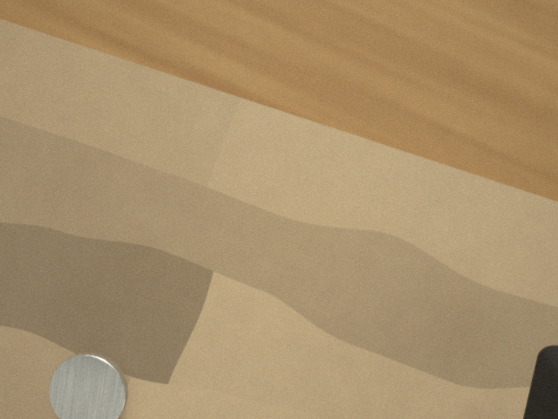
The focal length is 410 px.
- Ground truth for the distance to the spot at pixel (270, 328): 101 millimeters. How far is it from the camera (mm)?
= 101
